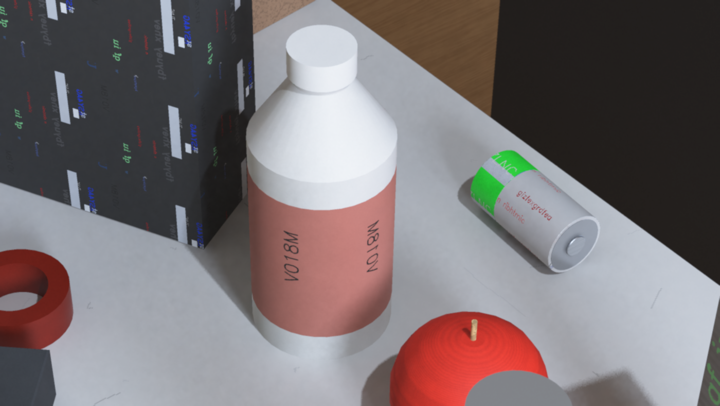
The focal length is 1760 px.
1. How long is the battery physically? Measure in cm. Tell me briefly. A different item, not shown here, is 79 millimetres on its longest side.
The overall length of the battery works out to 6.9 centimeters.
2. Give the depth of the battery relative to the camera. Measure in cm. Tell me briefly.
The battery has a depth from the camera of 84.9 centimeters.
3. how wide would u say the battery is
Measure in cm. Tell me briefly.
The width of the battery is 3.3 centimeters.
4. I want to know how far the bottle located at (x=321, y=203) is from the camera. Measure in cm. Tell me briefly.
The range from the camera to the bottle located at (x=321, y=203) is 75 centimeters.
